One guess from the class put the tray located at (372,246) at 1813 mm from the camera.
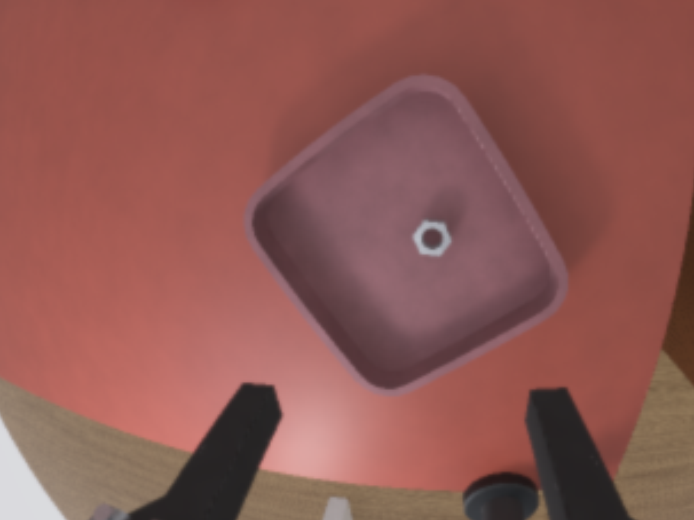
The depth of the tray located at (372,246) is 314 mm.
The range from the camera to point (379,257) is 316 mm.
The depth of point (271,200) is 325 mm.
